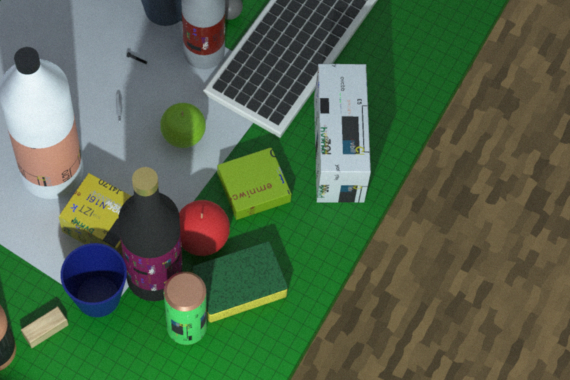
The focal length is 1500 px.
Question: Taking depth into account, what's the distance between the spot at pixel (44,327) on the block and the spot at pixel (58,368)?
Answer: 0.06 m.

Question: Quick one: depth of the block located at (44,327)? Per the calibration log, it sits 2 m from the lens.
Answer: 2 m.

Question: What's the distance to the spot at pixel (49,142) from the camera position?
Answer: 1.96 m.

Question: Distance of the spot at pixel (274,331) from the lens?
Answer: 2.04 m.

